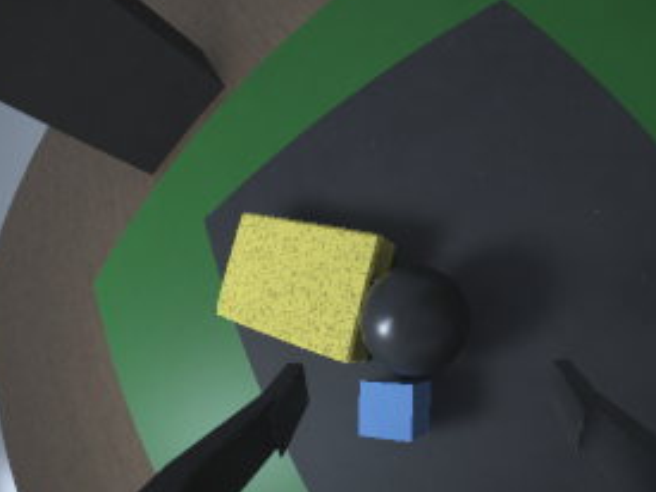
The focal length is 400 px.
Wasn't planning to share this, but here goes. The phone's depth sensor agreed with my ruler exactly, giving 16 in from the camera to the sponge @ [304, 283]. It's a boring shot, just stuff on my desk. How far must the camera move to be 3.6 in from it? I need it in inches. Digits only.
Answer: 12.4
